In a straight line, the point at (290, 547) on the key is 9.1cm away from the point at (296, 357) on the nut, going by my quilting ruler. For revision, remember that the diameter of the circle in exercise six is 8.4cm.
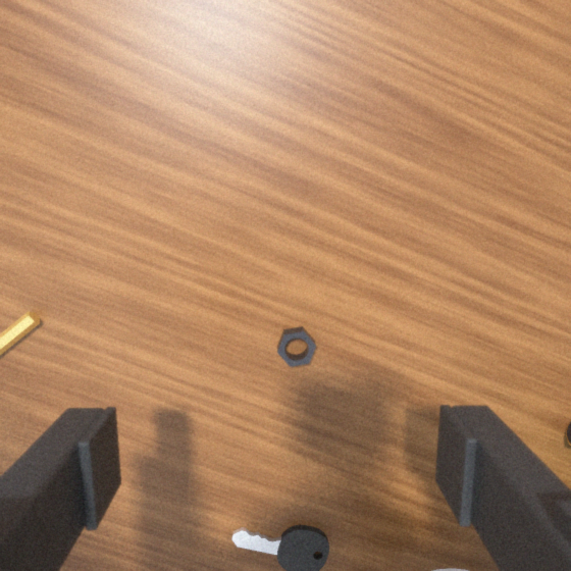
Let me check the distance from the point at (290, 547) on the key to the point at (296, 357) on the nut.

Straight line: 9.1cm.

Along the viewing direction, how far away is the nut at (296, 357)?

The camera is 19.4cm from the nut at (296, 357).

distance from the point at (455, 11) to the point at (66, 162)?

I get 15.5cm.

